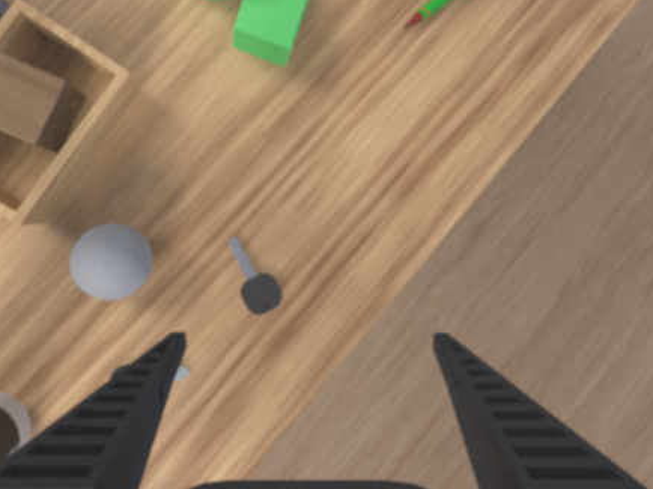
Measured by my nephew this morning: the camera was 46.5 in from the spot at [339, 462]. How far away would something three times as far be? Going by the figure you gave, it's 139.5 in.
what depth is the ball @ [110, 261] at The depth of the ball @ [110, 261] is 8.6 in.
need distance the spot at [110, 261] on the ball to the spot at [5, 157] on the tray The distance from the spot at [110, 261] on the ball to the spot at [5, 157] on the tray is 3.4 in.
